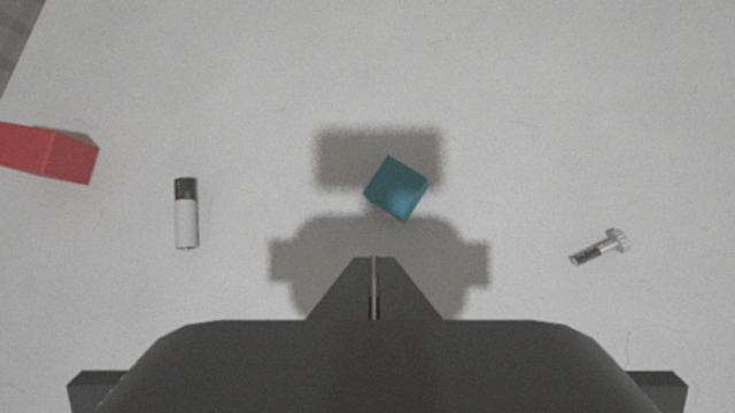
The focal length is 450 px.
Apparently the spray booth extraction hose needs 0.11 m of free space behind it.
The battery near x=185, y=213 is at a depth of 0.31 m.
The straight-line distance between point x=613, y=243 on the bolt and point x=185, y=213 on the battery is 0.278 m.
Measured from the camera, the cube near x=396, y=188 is 0.274 m away.
